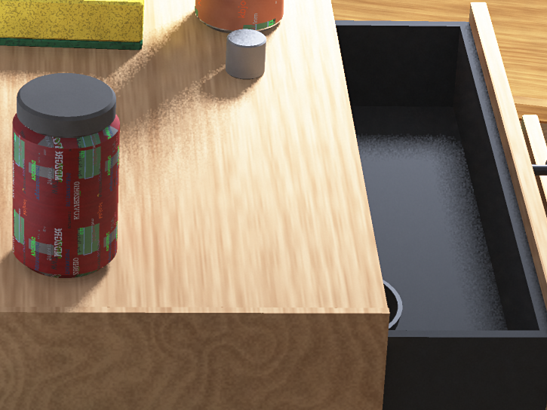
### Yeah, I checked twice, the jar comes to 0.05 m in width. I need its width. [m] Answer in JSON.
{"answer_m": 0.05}

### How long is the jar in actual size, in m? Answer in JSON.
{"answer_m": 0.1}

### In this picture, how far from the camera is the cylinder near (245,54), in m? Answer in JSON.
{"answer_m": 1.62}

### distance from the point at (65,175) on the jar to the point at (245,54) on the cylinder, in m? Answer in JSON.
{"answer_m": 0.24}

